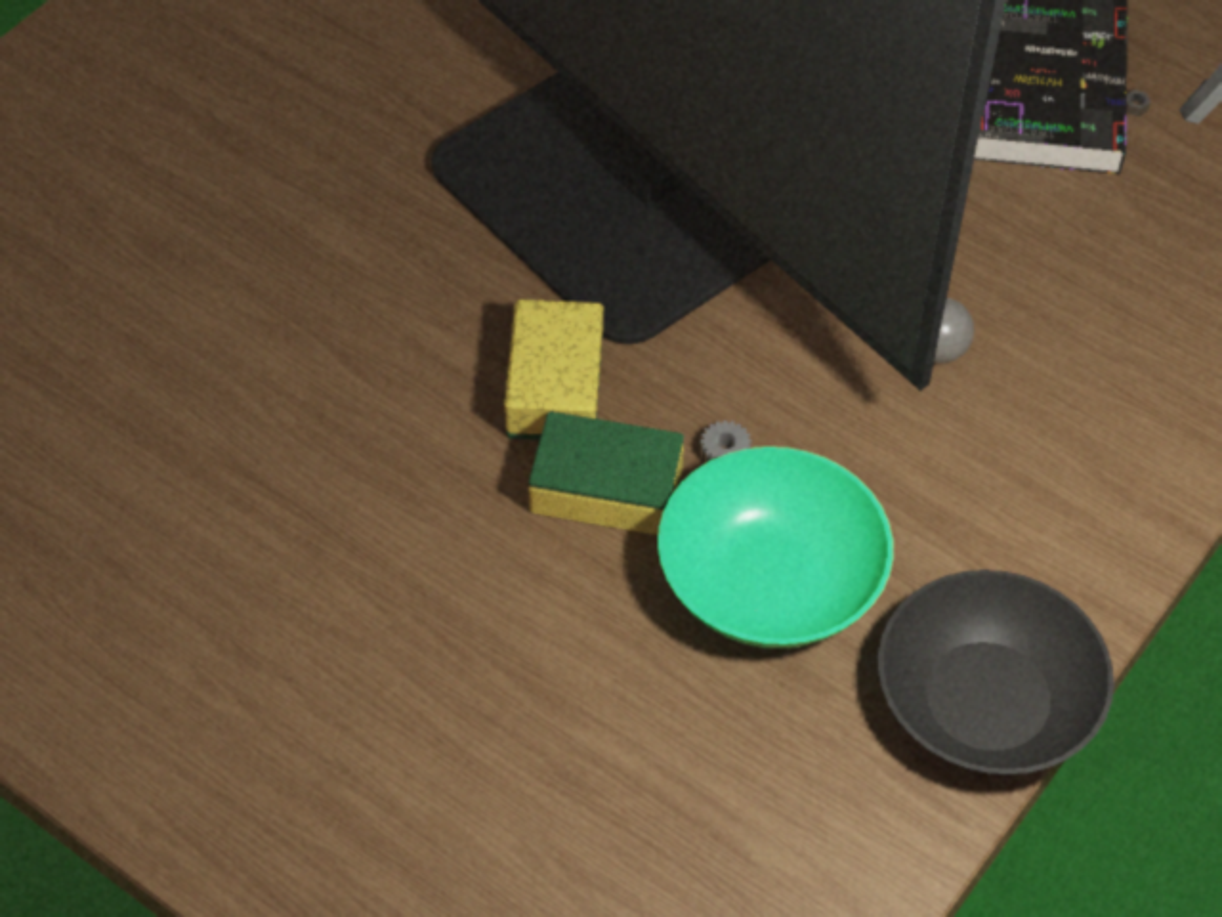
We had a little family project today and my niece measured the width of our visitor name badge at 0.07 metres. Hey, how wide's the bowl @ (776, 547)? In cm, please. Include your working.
Distance: about 140.3 cm
Opposite edges: (659, 547), (892, 547)
Apparent size = 892 - 659 = 233 px
Focal length: about 2360 px
True size = distance * apparent size / focal length = 140.3 * 233 / 2360 = 13.9 cm
